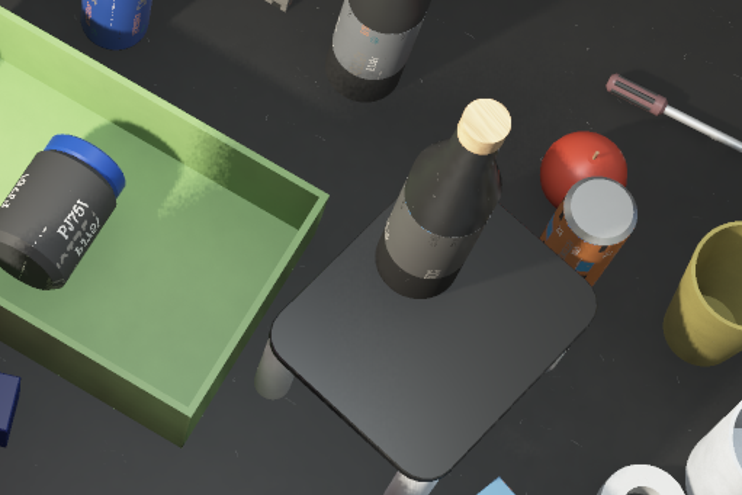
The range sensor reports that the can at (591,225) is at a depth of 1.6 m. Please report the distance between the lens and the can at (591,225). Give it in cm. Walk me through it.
Depth ≈ 160.0 cm, as given
Answer: 160.0 cm
